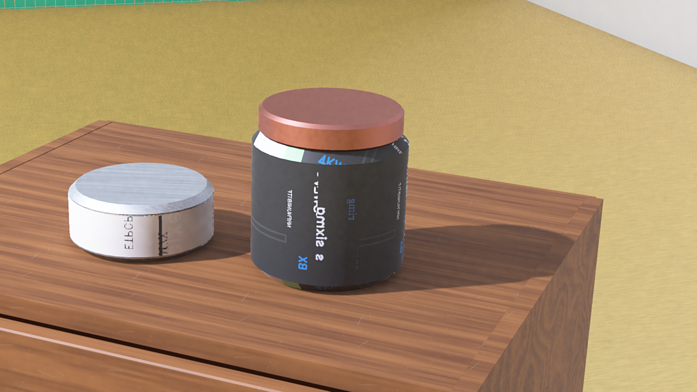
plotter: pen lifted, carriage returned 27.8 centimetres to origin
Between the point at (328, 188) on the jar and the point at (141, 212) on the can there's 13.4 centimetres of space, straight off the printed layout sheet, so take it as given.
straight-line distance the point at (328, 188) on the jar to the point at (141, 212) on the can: 13.4 centimetres
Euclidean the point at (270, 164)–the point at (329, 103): 6.1 centimetres
